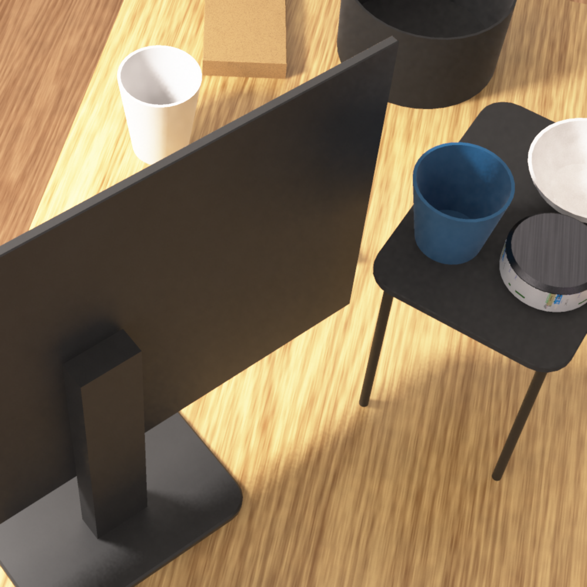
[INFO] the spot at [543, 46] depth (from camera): 1.646m
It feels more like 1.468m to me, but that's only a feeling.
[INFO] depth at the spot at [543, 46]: 1.646m
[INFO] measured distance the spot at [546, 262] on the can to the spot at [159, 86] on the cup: 0.55m
